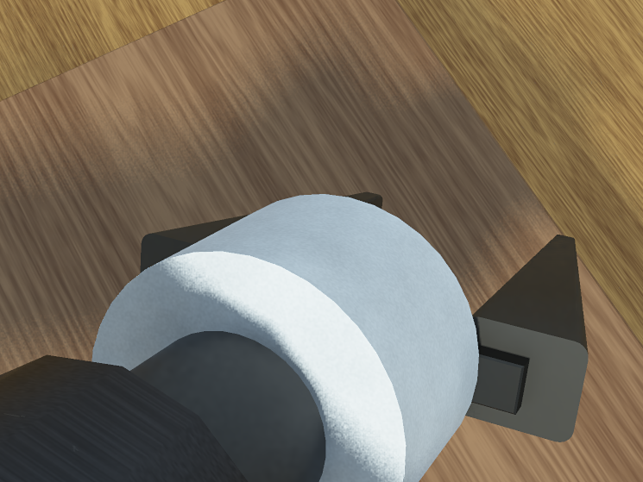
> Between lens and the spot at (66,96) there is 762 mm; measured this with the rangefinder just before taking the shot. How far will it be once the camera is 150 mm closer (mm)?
612 mm
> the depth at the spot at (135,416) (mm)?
199 mm
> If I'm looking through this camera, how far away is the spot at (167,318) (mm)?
276 mm
